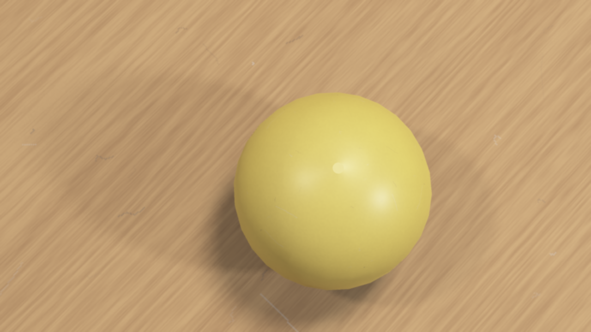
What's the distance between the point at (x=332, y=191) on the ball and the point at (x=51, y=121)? approx. 129 mm
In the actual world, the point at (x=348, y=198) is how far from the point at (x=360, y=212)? approx. 6 mm
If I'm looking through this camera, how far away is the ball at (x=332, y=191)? approx. 292 mm
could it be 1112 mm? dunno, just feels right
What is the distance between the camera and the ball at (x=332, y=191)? approx. 292 mm
